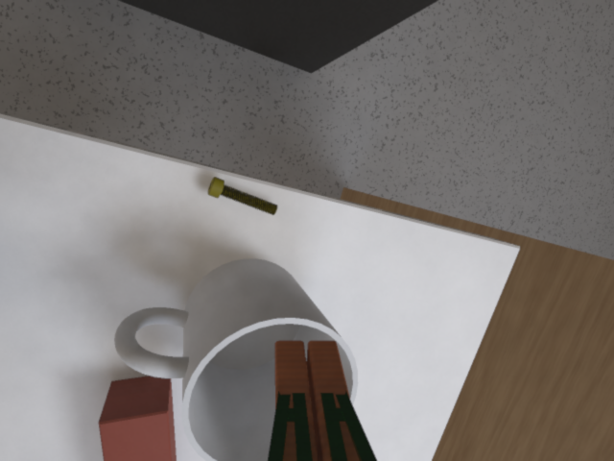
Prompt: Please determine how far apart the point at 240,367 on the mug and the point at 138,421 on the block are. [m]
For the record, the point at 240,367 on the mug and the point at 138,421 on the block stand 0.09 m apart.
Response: 0.09 m

